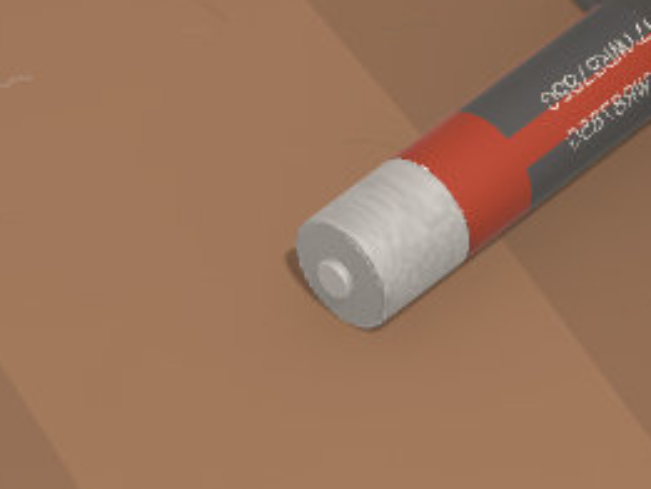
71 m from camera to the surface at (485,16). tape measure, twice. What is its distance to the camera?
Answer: Roughly 71 centimeters. The 71 m figure must have the wrong number or unit.
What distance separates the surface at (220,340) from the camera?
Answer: I'd say 67 centimeters.
